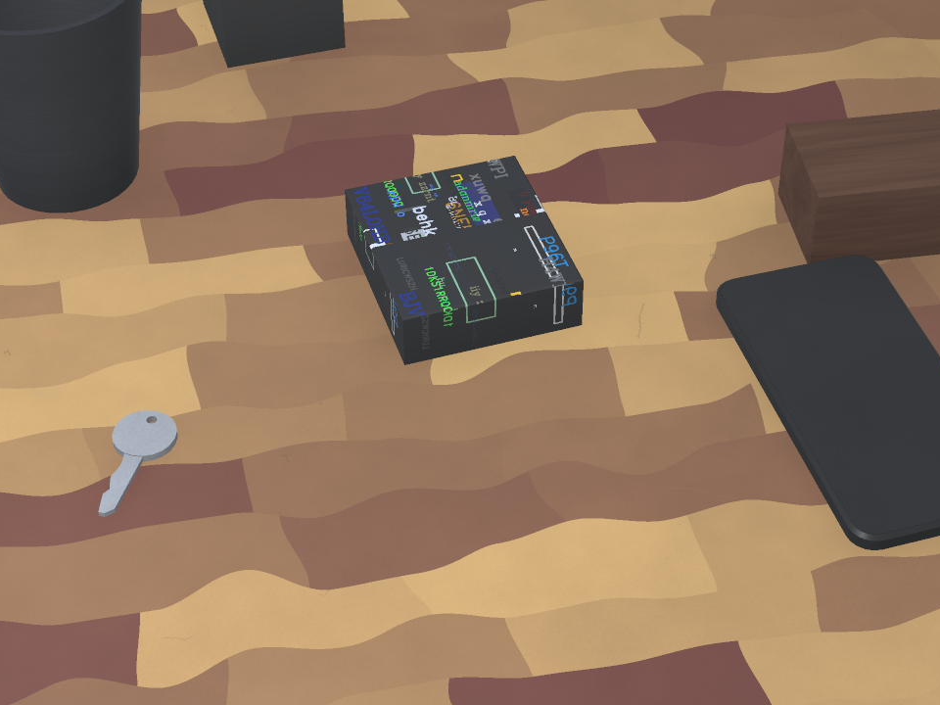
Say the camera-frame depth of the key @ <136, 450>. 76 centimeters
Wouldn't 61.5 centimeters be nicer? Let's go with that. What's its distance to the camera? 76 centimeters
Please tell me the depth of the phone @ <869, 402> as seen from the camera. 78 centimeters
